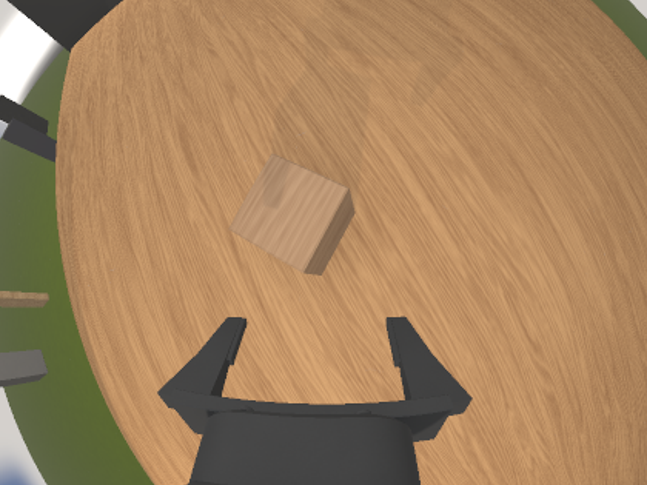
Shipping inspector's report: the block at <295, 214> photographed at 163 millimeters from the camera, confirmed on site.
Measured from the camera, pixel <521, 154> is 205 millimeters away.
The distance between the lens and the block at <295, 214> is 163 millimeters.
